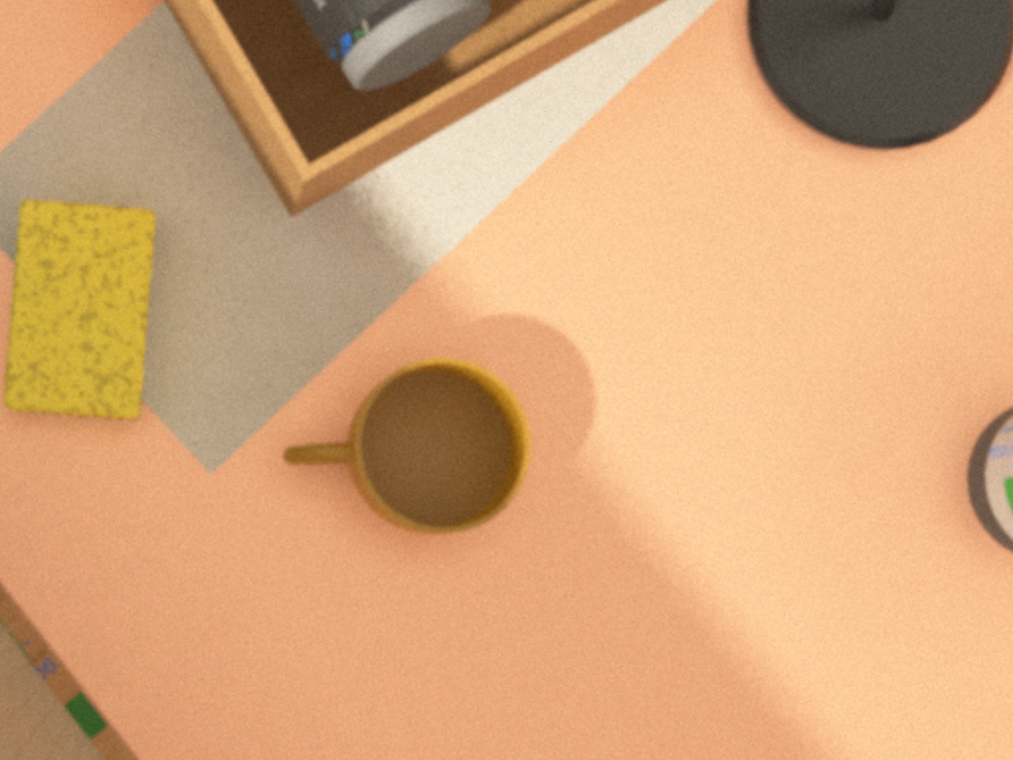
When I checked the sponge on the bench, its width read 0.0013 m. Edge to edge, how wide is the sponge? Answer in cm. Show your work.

0.0013 m can't be right, so I'll go by the picture.
Depth ~ 166.8 cm
Edges: (12, 304), (147, 315)
Span in the image = sqrt((147 - 12)**2 + (315 - 304)**2) = 135 px
Focal length ~ 3130 px
Actual span = depth * span in the image / focal length = 166.8 * 135 / 3130 = 7.2 cm
